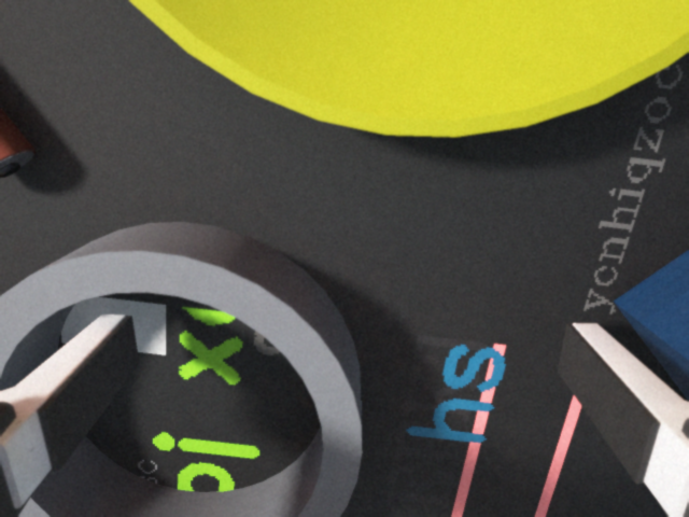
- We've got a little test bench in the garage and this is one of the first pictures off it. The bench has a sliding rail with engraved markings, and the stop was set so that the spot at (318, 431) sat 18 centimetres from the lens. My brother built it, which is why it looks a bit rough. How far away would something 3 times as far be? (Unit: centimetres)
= 54
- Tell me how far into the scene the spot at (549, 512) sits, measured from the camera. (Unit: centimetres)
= 19
